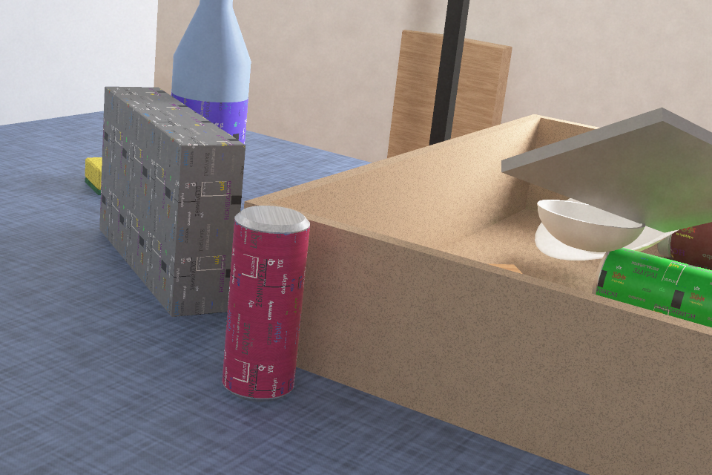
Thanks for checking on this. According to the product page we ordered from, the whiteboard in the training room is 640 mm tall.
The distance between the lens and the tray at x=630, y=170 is 839 mm.
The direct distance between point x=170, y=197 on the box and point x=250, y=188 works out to 420 mm.
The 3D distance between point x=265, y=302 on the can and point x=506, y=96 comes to 3342 mm.
